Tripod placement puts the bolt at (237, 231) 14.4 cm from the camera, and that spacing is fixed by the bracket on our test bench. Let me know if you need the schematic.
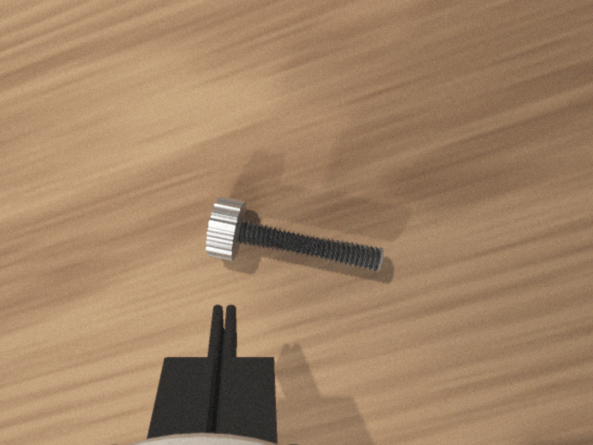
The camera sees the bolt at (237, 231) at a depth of 14.4 cm.
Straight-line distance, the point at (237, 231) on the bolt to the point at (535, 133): 10 cm.
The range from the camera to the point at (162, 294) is 16.1 cm.
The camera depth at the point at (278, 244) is 14.5 cm.
